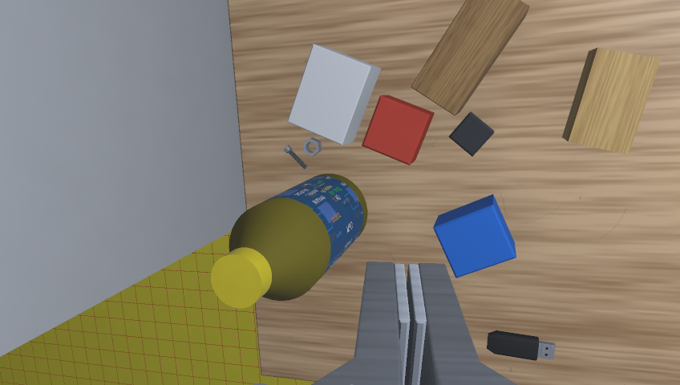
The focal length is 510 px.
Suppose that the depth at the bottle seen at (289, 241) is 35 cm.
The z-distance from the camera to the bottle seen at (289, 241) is 35 cm.
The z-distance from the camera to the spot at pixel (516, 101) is 44 cm.
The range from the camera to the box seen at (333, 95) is 44 cm.
